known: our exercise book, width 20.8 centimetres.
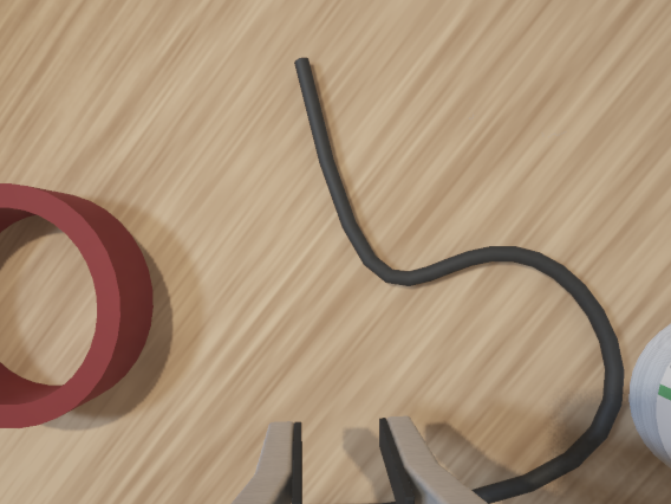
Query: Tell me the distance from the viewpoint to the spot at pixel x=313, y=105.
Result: 16.4 centimetres, roughly.
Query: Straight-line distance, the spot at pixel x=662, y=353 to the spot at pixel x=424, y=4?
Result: It's about 15.9 centimetres.
